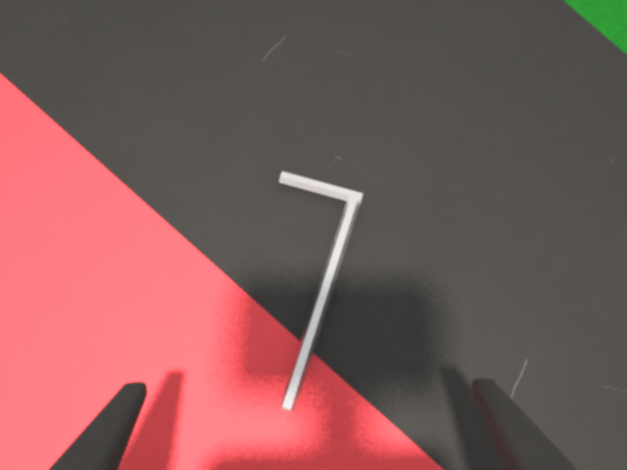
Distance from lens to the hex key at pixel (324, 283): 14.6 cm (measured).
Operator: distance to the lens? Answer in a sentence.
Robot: The camera is 14.6 cm from the hex key at pixel (324, 283).
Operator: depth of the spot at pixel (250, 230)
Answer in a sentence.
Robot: The depth is 15.7 cm.
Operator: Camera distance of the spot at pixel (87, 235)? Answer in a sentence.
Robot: It's 15.3 cm away.
